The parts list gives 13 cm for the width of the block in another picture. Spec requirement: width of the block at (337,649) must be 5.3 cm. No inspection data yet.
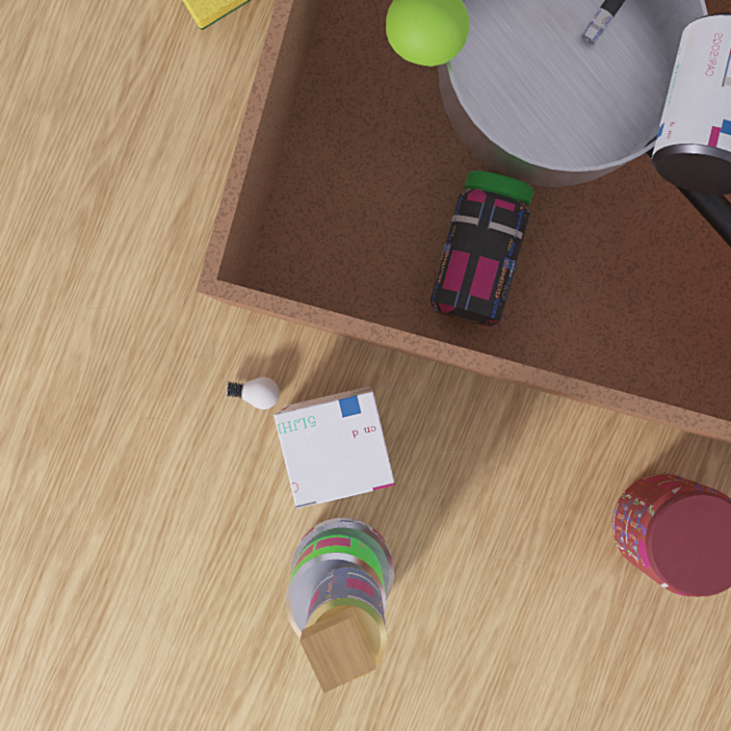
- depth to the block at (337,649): 82.9 cm
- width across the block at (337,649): 3.7 cm
